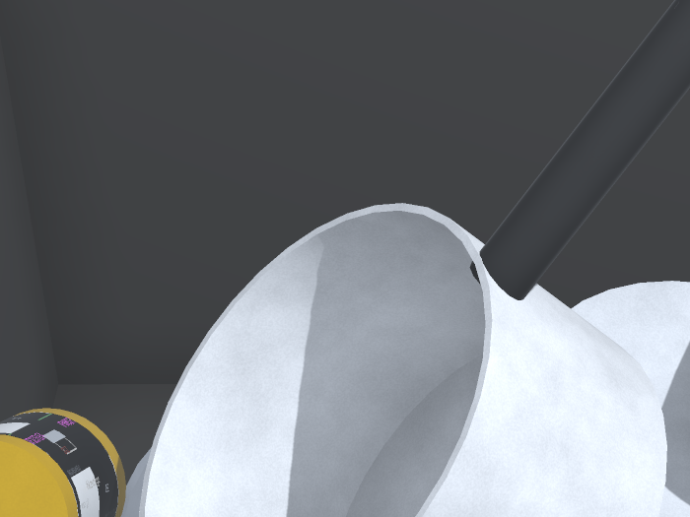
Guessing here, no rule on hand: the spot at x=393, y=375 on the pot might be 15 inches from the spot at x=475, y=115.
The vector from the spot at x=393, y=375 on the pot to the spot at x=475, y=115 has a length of 7.9 inches.
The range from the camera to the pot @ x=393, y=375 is 51.5 inches.
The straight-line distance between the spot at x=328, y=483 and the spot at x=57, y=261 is 10.8 inches.
